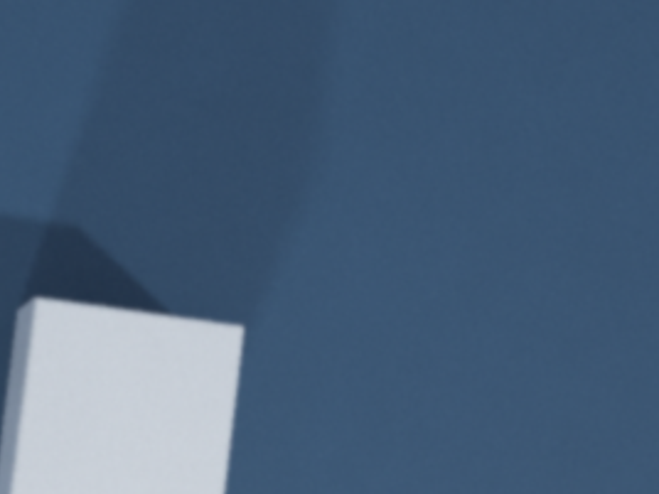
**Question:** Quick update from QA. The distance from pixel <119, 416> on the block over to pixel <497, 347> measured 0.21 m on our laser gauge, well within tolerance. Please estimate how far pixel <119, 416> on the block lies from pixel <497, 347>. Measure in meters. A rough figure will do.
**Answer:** 0.21 m

